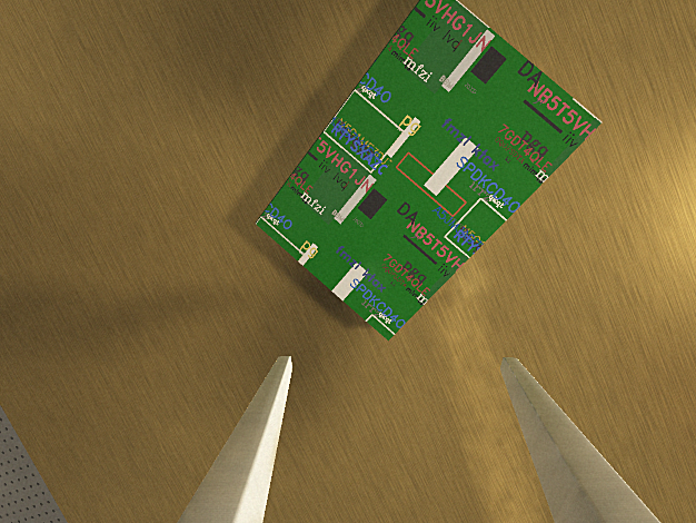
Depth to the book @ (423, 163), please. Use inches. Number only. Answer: 8.5
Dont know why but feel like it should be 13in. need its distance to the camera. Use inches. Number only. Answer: 8.5
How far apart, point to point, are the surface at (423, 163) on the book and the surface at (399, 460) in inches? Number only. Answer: 8.9
